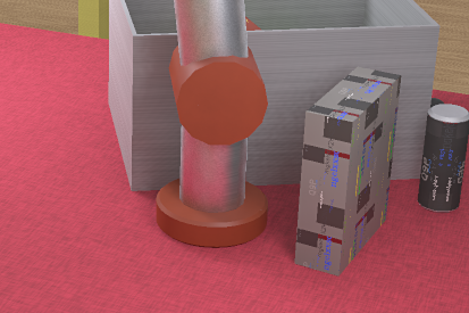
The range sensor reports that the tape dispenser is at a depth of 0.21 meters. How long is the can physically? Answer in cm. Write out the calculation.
Depth ≈ 155.9 cm
Edges: (437, 212), (450, 105)
Apparent span = √((450 − 437)² + (212 − 105)²) = 108 px
Focal length ≈ 1220 px
Actual span = depth × apparent span ÷ focal length = 155.9 × 108 ÷ 1220 = 13.8 cm
